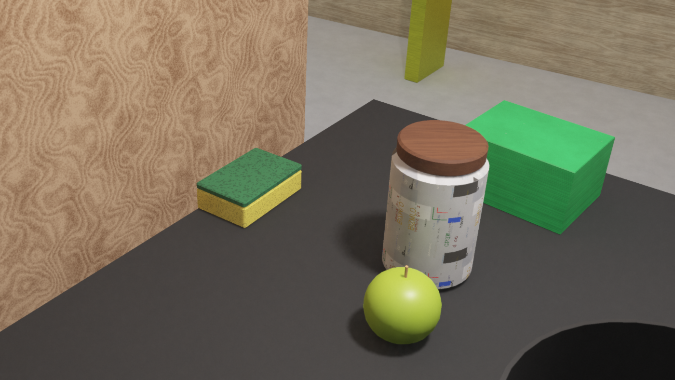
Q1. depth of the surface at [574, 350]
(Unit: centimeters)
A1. 48.8 centimetres

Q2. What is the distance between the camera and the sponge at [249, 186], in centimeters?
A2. 76.2 centimetres

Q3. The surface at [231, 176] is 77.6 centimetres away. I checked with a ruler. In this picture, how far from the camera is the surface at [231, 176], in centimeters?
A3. 77.6 centimetres

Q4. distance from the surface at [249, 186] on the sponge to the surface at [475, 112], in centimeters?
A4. 188.9 centimetres

